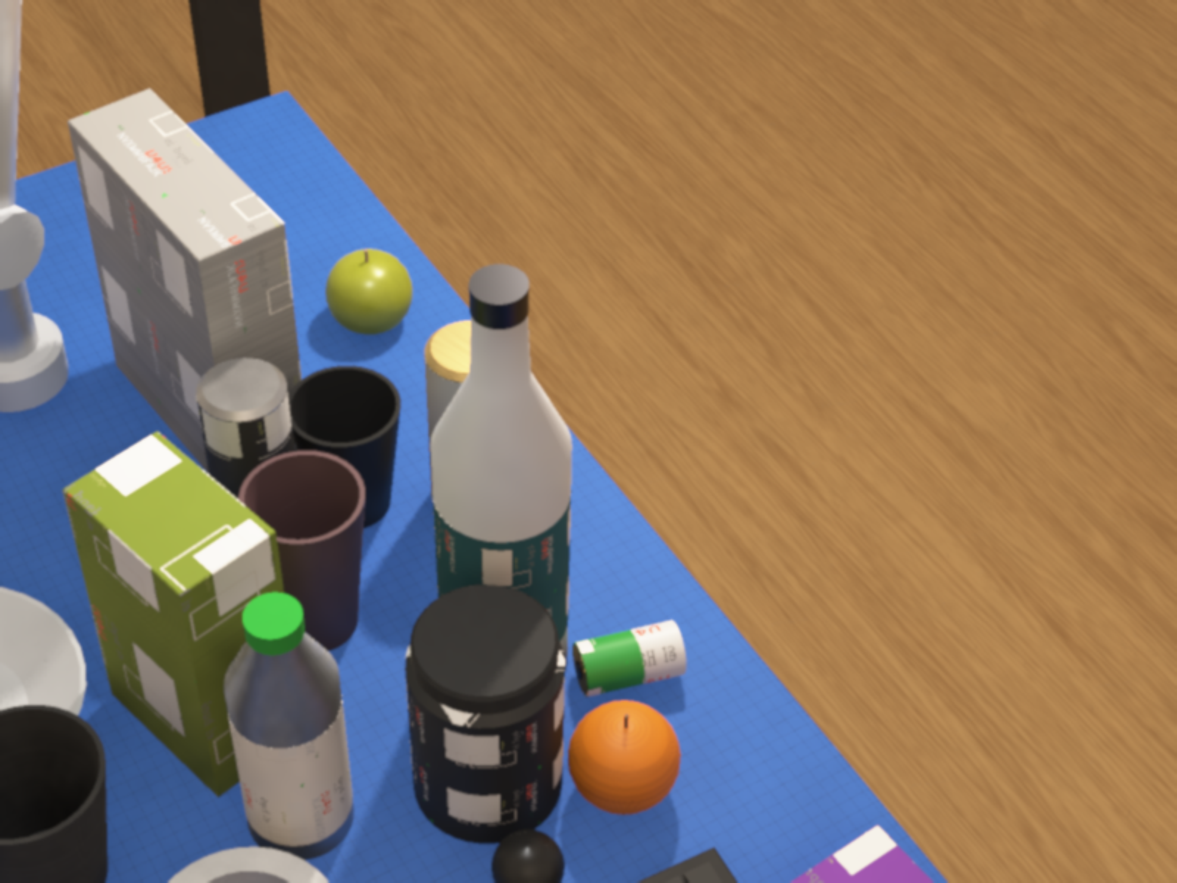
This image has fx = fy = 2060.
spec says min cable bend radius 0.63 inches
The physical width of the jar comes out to 3.2 inches.
